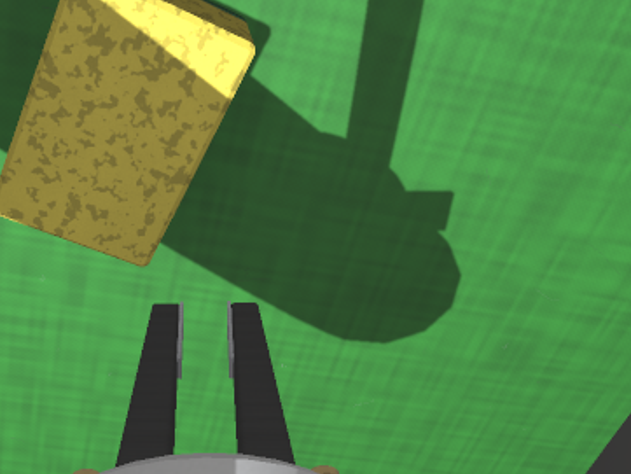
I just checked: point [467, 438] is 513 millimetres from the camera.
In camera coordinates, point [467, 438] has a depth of 513 millimetres.
